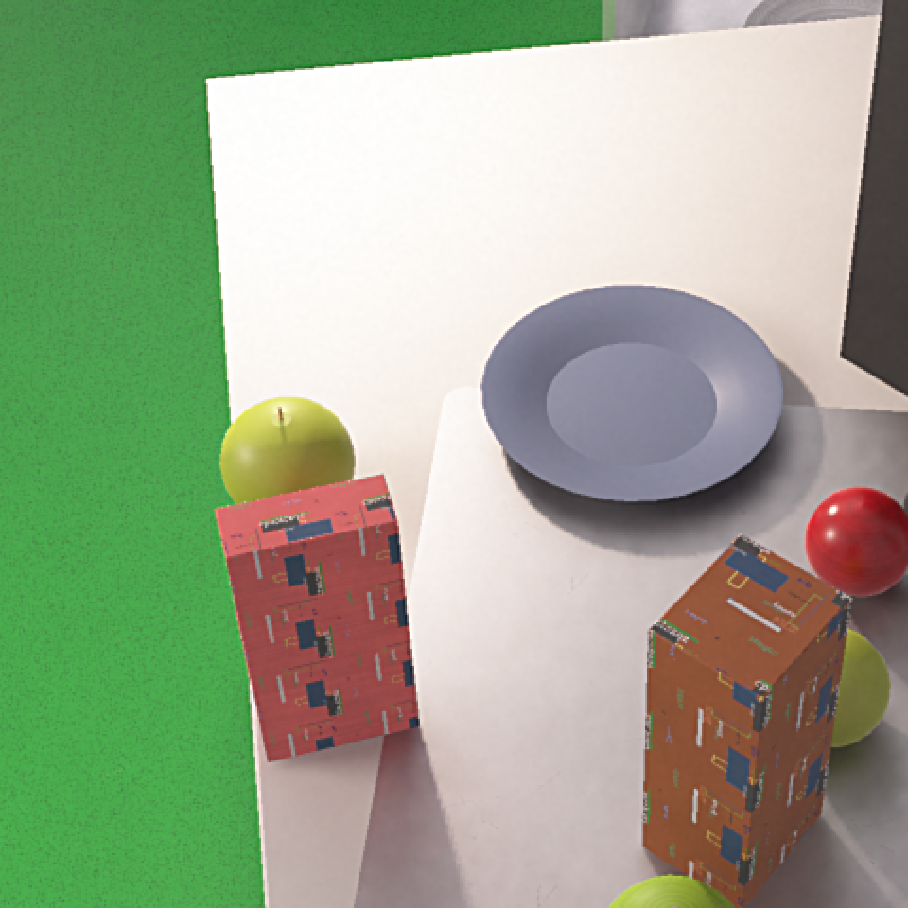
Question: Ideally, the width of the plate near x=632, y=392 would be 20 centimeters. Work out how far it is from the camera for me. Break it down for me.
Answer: Actual size: about 19.8 cm
Opposite edges: (481, 392), (782, 392)
Size in pixels = 782 - 481 = 301 px
Focal length: about 2090 px
Depth = focal length * actual size / size in pixels = 2090 * 19.8 / 301 = 137.5 cm
